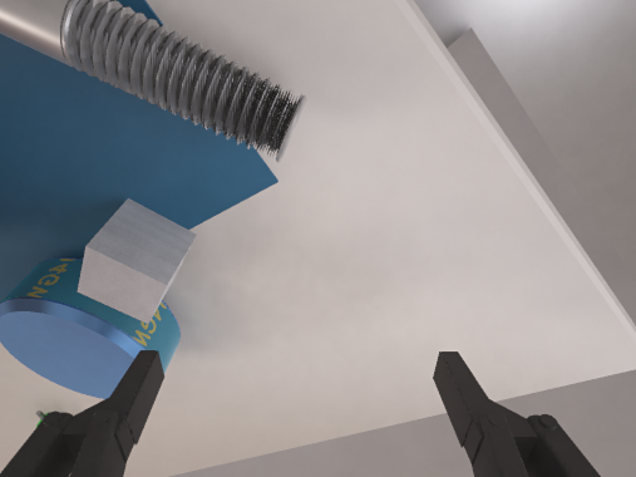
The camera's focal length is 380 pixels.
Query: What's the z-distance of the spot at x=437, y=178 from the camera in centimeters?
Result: Around 13.2 cm.
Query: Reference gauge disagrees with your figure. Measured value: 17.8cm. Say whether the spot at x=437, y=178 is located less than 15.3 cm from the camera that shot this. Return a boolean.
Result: False
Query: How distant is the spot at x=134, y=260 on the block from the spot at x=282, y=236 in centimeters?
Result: Around 7.8 cm.
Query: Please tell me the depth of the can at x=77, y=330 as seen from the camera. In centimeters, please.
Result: Around 21.3 cm.
